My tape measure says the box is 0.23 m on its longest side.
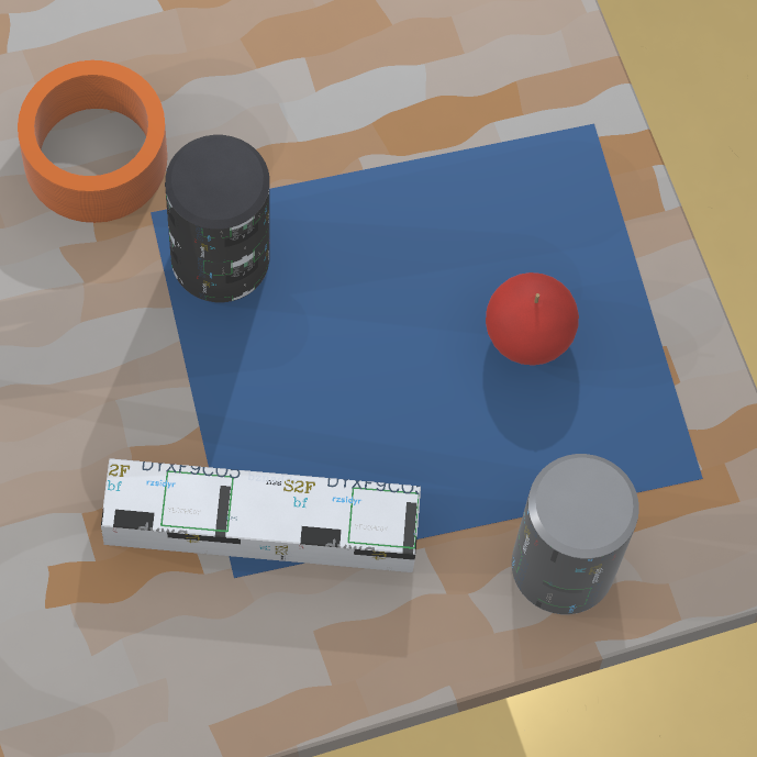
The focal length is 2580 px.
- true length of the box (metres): 0.23
